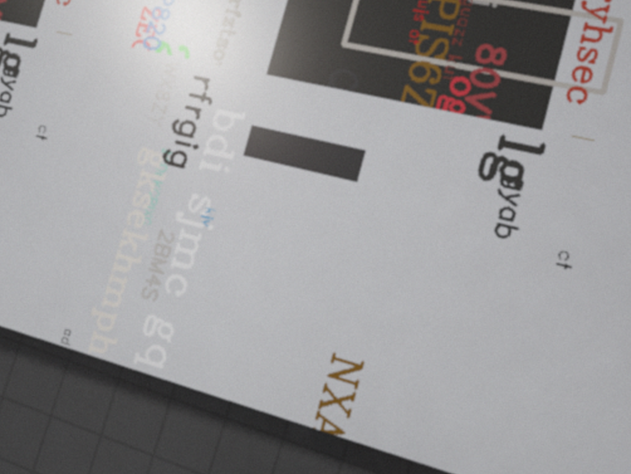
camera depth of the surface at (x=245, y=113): 98mm
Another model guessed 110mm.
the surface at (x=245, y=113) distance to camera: 98mm
